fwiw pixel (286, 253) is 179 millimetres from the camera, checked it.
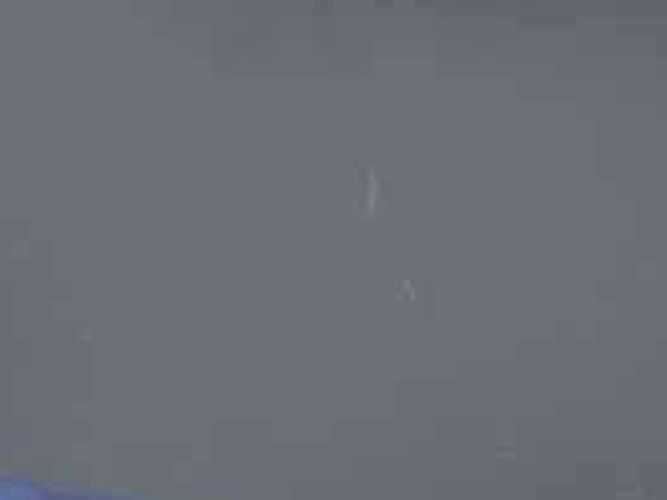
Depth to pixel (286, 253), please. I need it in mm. 179 millimetres
